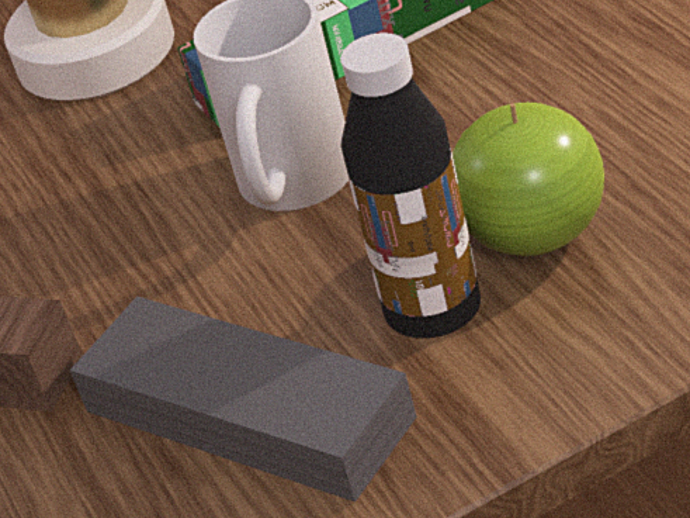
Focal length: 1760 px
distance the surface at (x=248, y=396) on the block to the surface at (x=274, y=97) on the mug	18 cm
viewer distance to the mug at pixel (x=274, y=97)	91 cm
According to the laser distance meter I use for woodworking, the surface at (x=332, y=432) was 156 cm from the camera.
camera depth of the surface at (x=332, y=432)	156 cm
